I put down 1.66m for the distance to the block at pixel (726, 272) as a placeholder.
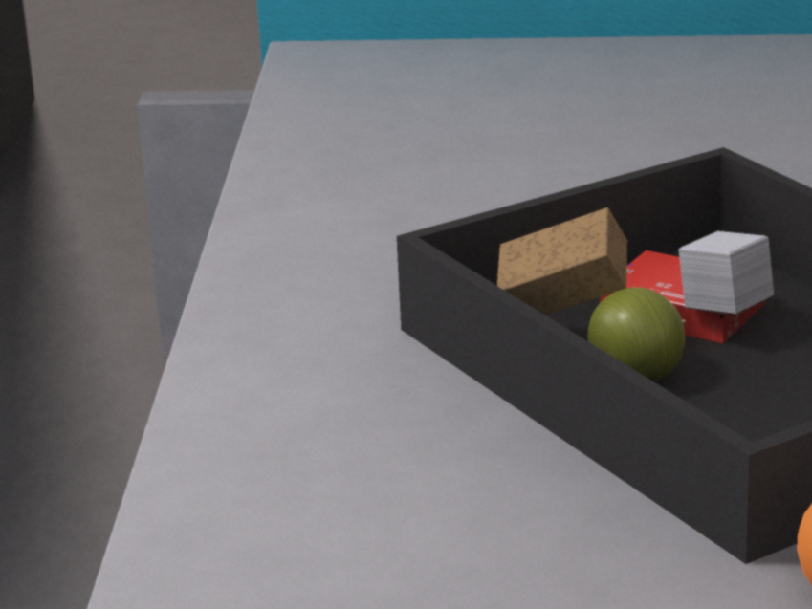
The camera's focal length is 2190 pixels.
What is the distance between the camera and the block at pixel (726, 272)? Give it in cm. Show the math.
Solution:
Actual size ~ 6.3 cm
Edges: (682, 277), (770, 268)
Apparent size = sqrt((770 - 682)**2 + (277 - 268)**2) = 88 px
Depth = focal length * actual size / apparent size = 2190 * 6.3 / 88 = 156.8 cm
